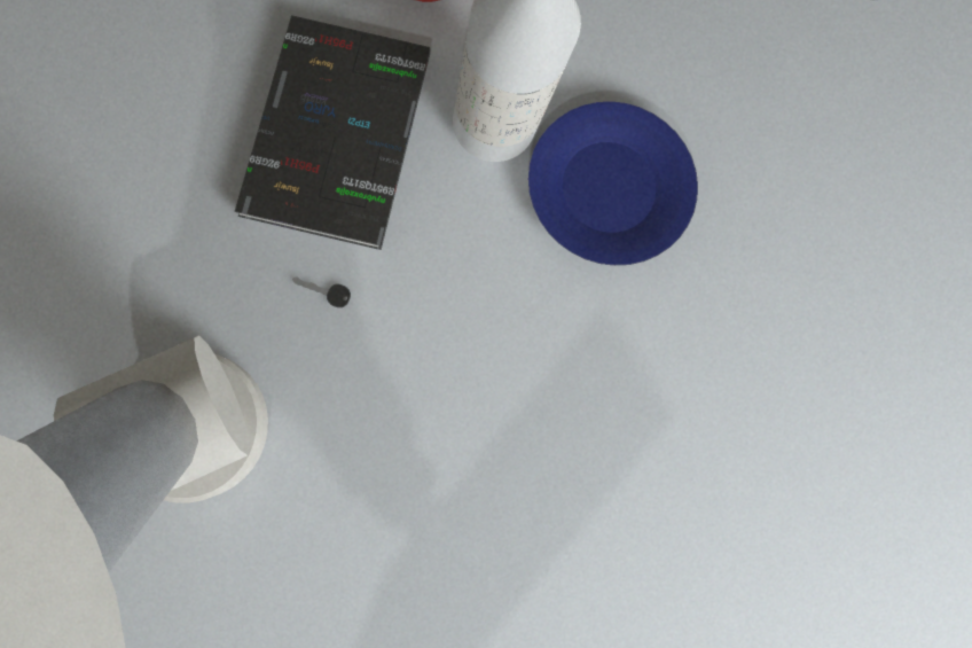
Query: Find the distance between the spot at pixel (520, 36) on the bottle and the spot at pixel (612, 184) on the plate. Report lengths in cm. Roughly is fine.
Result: approximately 24 cm
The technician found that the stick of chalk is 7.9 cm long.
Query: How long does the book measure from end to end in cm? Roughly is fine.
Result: approximately 19 cm
